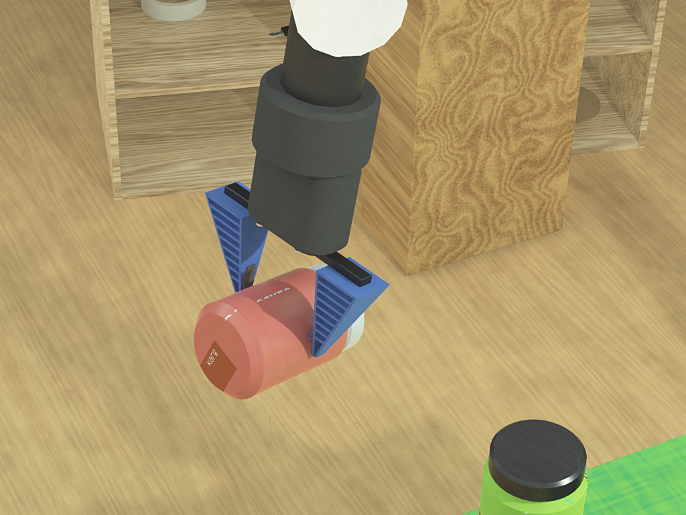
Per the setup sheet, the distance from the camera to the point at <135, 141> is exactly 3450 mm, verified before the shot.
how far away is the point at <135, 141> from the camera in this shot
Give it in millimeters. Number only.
3450
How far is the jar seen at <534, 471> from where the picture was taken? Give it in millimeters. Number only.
1358
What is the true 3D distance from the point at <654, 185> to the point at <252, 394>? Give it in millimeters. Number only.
2049
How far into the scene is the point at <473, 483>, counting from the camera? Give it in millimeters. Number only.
2769
